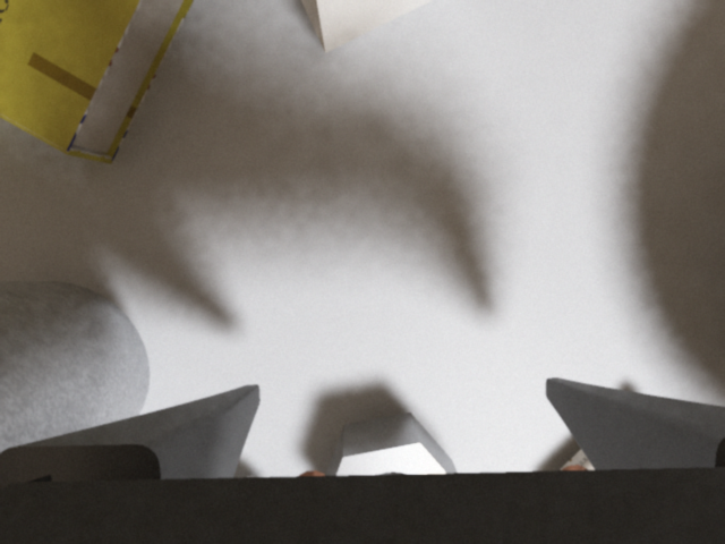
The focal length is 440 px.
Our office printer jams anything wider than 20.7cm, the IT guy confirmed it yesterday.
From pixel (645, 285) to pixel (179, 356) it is 15.2cm.
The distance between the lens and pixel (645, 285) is 14.3cm.
